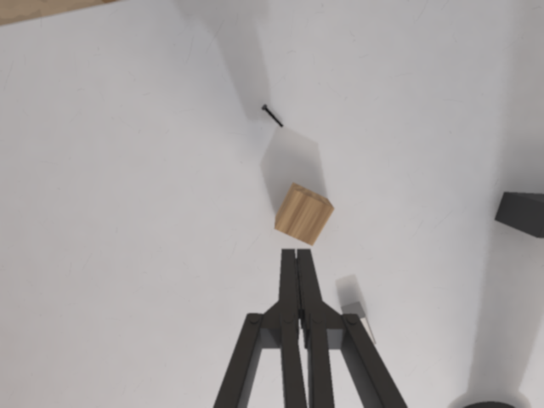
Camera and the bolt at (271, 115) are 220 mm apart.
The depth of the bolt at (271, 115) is 220 mm.
